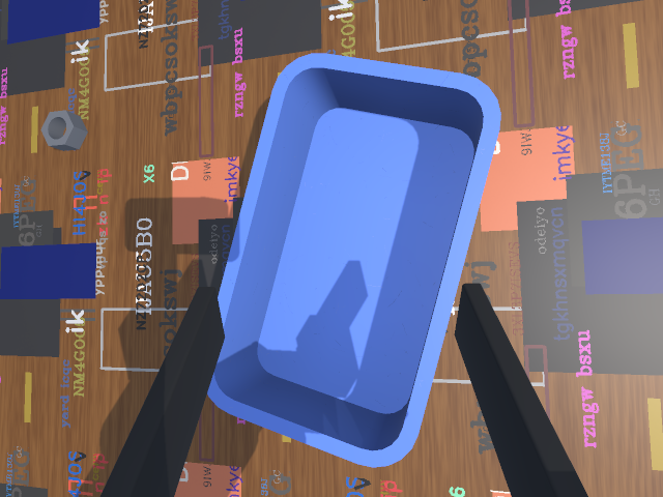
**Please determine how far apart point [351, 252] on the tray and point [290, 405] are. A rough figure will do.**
Approximately 7 centimeters.

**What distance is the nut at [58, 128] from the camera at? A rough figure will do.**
Close to 25 centimeters.

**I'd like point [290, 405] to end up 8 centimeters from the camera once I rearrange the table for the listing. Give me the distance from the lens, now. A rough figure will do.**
The depth is 18 centimeters.

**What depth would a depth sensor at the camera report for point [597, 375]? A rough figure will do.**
Somewhere near 18 centimeters.

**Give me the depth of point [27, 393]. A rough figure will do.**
I'd say 25 centimeters.

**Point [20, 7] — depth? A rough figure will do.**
The camera is 26 centimeters from point [20, 7].

